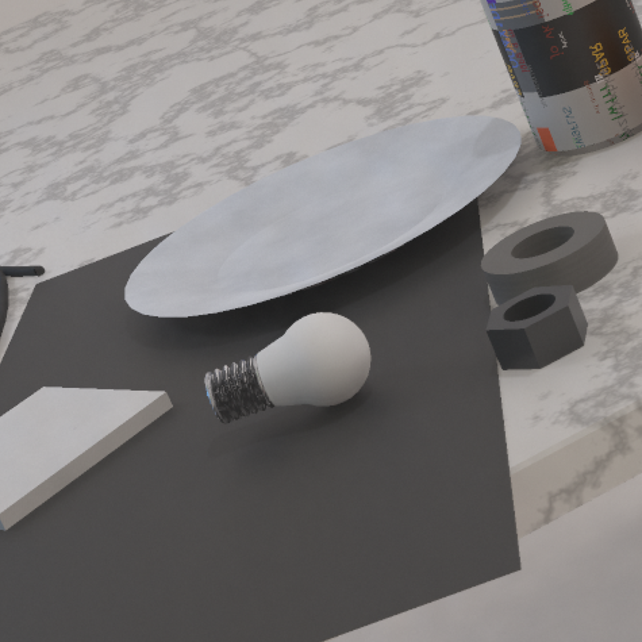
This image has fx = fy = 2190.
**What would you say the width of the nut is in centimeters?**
4.2 centimetres.

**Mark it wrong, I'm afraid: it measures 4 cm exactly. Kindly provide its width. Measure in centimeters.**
4 centimetres.

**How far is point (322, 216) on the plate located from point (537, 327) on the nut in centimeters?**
31.9 centimetres.

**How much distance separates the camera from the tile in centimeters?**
99.9 centimetres.

